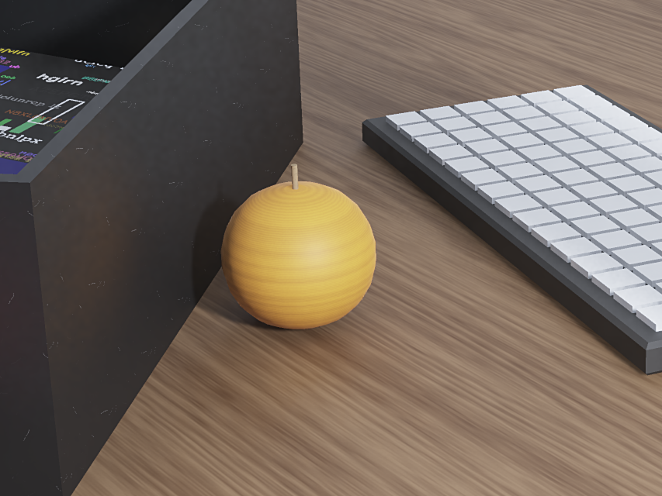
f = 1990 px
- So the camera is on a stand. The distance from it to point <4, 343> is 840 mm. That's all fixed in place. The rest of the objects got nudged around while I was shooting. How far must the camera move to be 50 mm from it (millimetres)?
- Going by the figure you gave, it's 790 mm.
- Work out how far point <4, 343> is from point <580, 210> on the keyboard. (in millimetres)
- I get 390 mm.
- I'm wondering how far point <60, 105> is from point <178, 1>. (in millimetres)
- Straight line: 162 mm.
